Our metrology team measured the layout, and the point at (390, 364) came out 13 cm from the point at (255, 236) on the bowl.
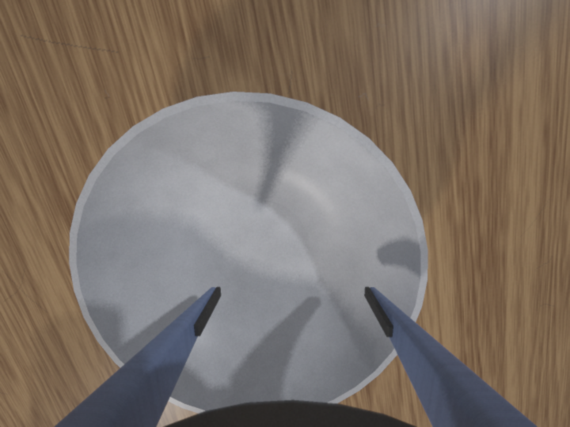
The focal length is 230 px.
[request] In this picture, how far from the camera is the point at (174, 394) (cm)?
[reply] The depth is 11.3 centimeters.
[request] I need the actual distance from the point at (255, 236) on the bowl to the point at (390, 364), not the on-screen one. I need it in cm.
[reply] 13 centimeters, as you mentioned.
